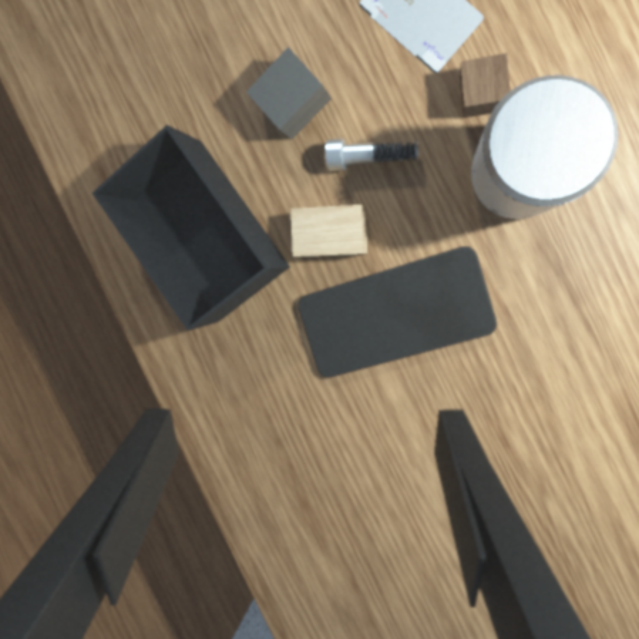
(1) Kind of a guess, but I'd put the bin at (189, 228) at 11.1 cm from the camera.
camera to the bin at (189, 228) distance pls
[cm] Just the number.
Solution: 45
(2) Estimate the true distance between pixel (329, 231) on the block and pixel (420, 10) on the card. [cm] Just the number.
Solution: 18.8
